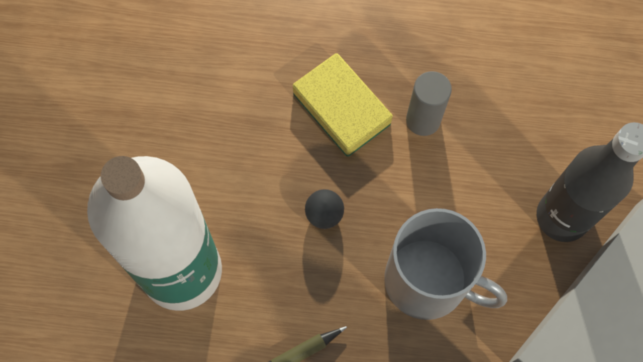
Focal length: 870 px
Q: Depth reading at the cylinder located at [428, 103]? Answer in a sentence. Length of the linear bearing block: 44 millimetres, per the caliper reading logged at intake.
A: Relative to the camera, the cylinder located at [428, 103] sits at a depth of 916 millimetres.
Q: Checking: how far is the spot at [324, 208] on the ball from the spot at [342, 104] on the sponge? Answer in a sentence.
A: Going straight from the spot at [324, 208] on the ball to the spot at [342, 104] on the sponge covers 129 millimetres.
